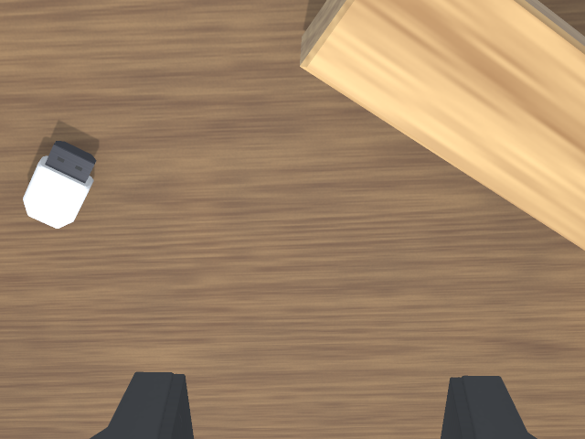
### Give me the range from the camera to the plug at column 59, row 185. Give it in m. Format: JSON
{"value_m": 0.236}

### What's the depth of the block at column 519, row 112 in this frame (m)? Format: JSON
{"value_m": 0.194}

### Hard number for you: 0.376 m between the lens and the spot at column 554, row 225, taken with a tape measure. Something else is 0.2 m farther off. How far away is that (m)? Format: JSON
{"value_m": 0.576}

